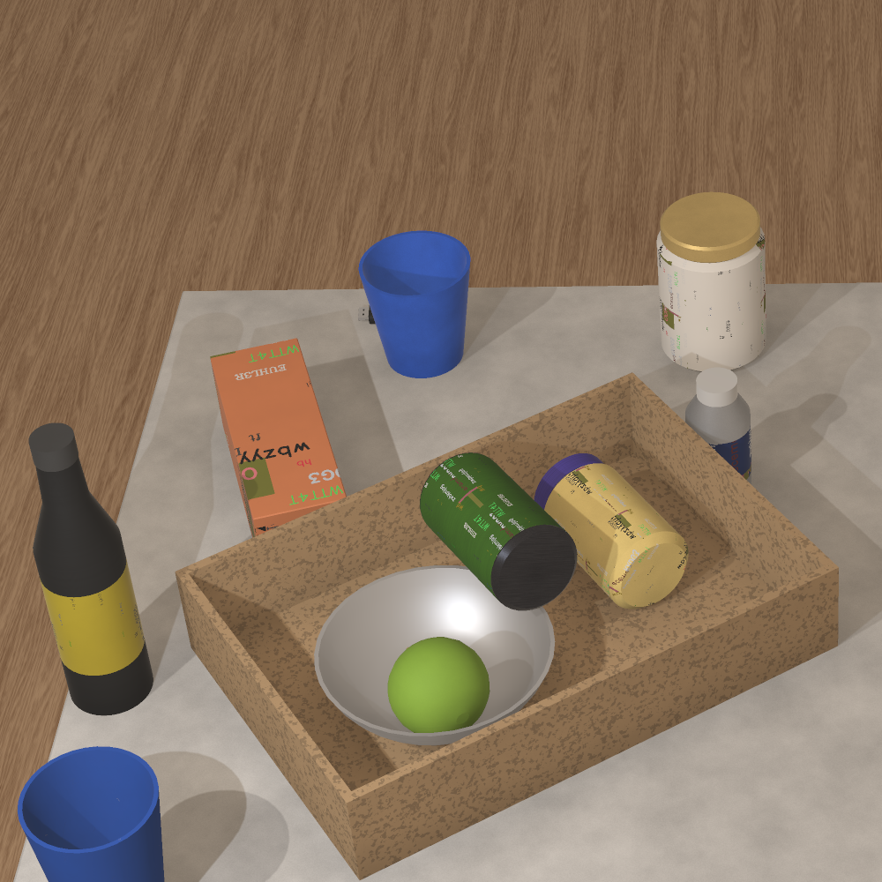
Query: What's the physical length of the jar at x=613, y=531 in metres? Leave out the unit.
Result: 0.13
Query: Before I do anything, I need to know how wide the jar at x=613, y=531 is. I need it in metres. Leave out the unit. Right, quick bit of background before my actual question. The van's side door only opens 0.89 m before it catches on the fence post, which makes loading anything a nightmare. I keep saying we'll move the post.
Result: 0.06
